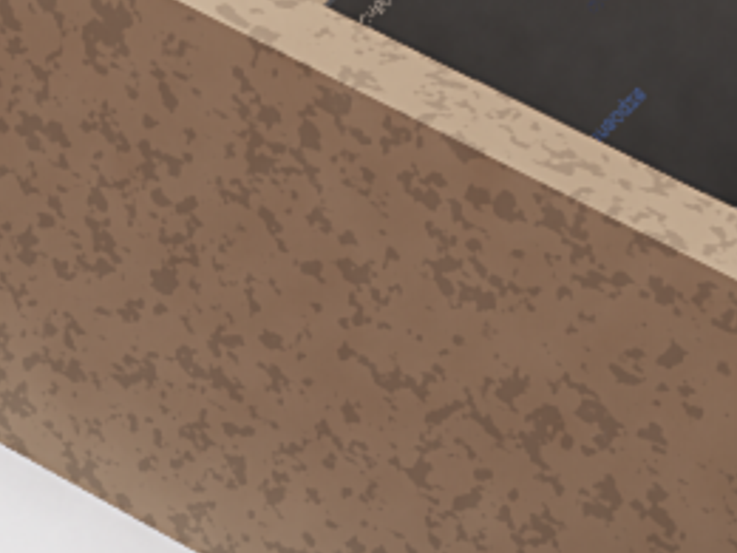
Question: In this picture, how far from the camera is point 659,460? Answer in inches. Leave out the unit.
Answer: 15.8

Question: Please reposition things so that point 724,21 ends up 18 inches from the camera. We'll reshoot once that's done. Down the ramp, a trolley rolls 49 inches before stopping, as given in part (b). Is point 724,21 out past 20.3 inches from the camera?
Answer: nope

